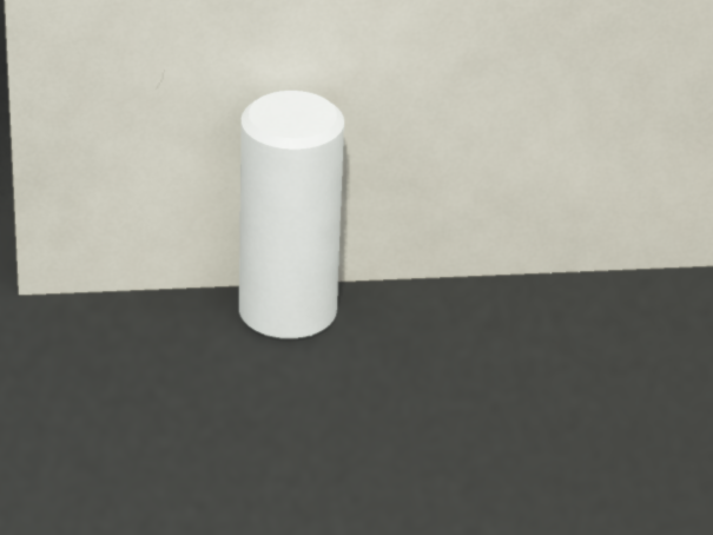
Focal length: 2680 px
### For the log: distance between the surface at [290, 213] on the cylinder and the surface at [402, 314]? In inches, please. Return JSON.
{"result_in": 1.5}

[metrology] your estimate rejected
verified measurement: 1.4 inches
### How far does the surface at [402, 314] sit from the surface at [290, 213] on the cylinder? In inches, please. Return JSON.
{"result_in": 1.4}

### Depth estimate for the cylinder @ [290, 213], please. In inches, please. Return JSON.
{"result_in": 17.8}

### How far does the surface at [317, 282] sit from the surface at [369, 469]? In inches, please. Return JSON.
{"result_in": 1.5}

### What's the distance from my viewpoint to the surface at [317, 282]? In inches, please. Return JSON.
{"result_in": 18.2}

